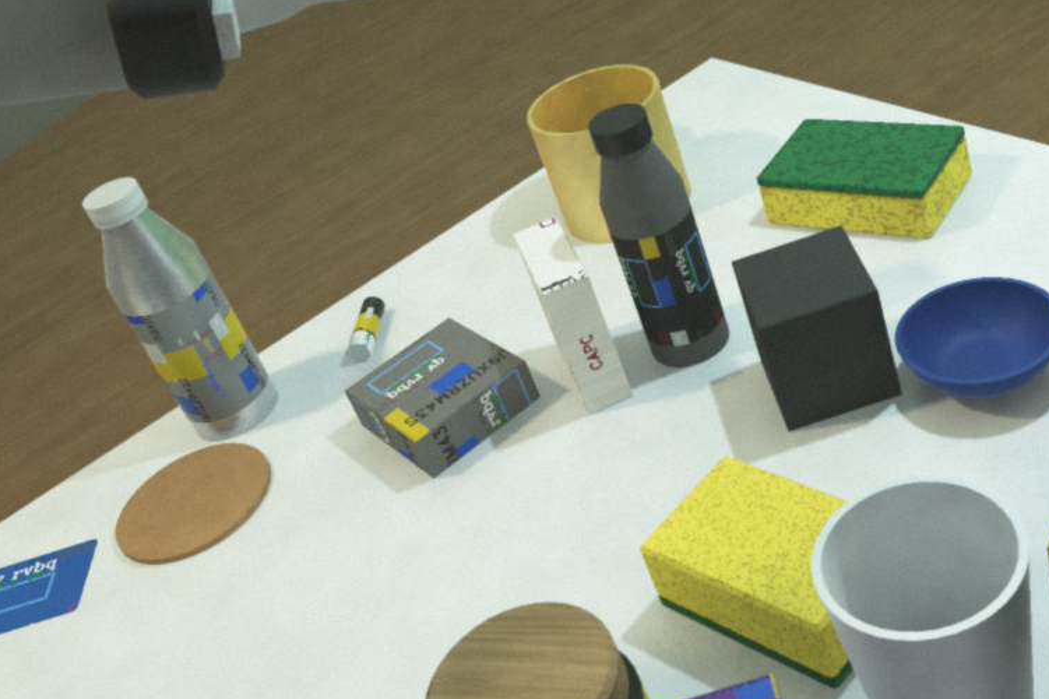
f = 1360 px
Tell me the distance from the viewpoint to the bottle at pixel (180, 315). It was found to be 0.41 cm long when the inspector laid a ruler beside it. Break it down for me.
0.41 cm can't be right, so I'll go by the picture.
Real span ≈ 16.3 cm
Opposite edges: (105, 185), (246, 431)
Apparent span = √((246 − 105)² + (431 − 185)²) = 284 px
Distance from the camera = focal length × real span ÷ apparent span = 1360 × 16.3 ÷ 284 = 78.1 cm
